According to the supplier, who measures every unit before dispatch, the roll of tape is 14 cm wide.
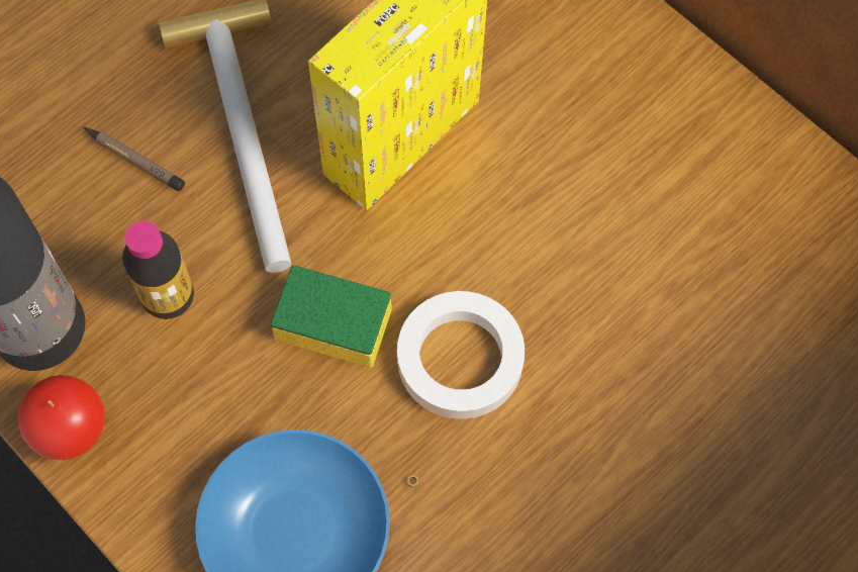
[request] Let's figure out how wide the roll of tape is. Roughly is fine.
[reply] I'll go with the given 14 cm.
